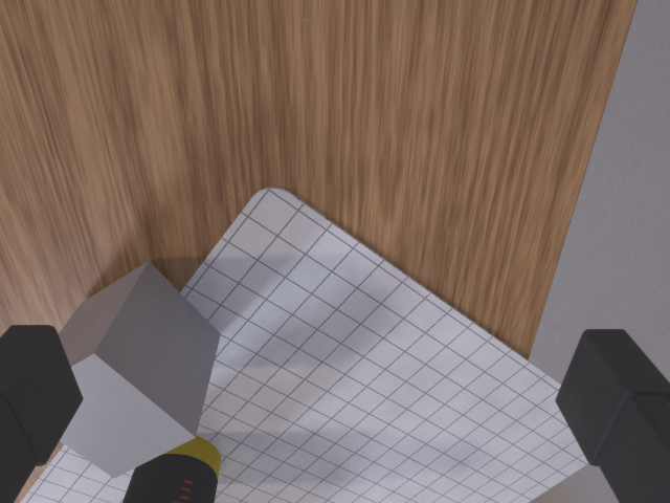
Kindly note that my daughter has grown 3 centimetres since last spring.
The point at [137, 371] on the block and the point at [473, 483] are 27 centimetres apart.
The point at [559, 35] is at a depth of 19 centimetres.
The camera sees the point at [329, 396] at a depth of 28 centimetres.
